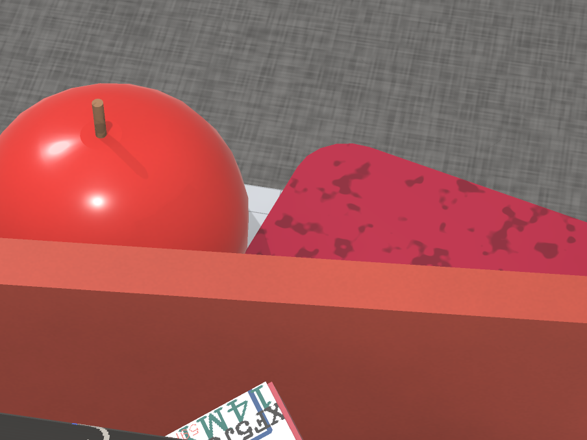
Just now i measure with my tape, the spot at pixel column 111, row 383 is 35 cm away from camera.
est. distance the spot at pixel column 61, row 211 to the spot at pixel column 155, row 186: 2 cm.
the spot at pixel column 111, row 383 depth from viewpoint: 35 cm.
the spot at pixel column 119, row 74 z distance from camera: 161.6 cm.
